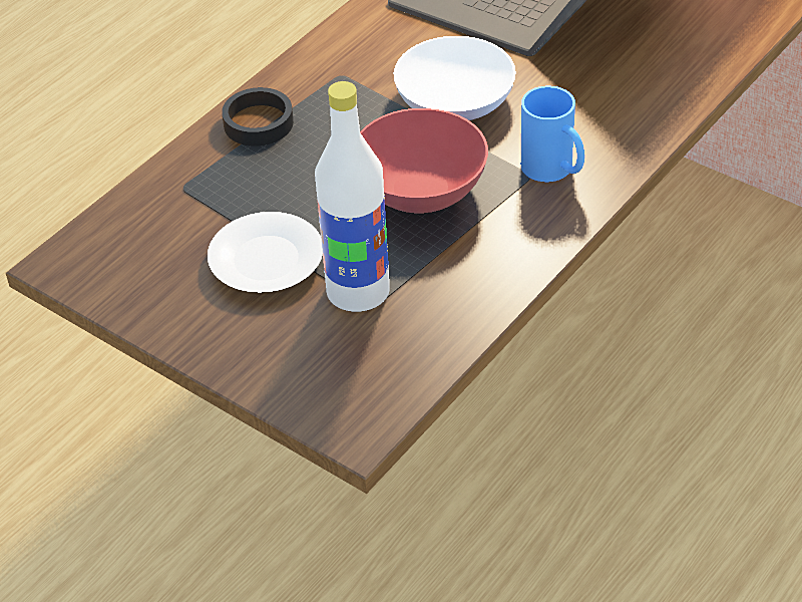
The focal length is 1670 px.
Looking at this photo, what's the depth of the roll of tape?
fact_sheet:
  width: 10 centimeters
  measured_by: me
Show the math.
Real size ≈ 10.0 cm, as given
Edge pixels: (223, 121), (292, 111)
Size in pixels = √((292 - 223)² + (121 - 111)²) = 70 px
Distance from the camera = focal length · real size / size in pixels = 1670 · 10.0 / 70 = 238.6 cm
